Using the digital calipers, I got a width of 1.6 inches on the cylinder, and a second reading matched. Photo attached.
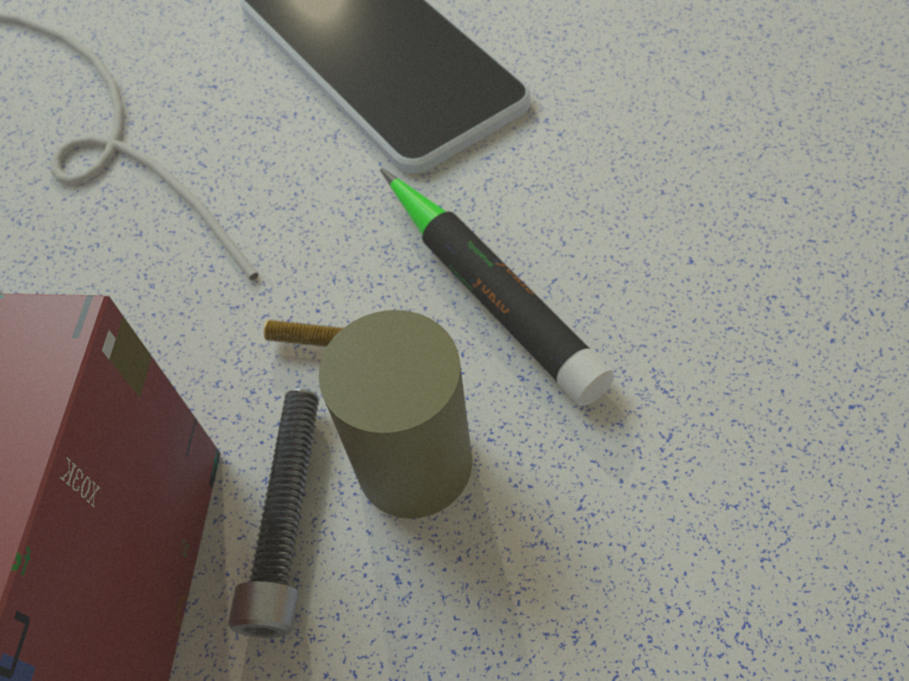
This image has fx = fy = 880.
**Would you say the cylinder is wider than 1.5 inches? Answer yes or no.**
yes

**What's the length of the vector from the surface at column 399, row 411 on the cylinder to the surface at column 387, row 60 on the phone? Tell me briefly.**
It comes to 9.2 inches.

